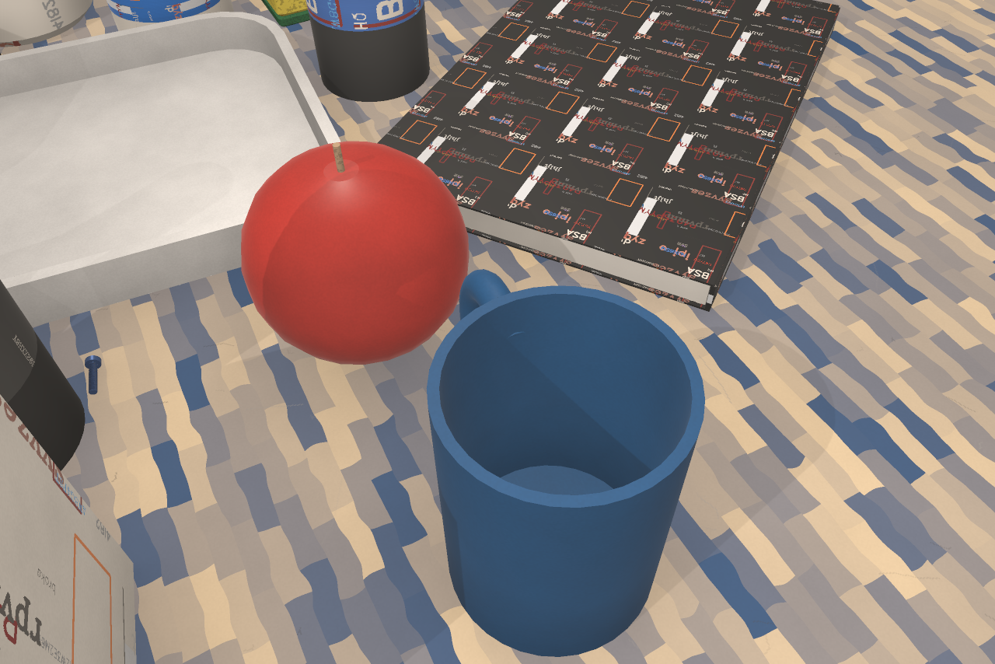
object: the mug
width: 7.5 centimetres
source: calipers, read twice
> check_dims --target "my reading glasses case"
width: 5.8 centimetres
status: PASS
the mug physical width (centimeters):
7.5
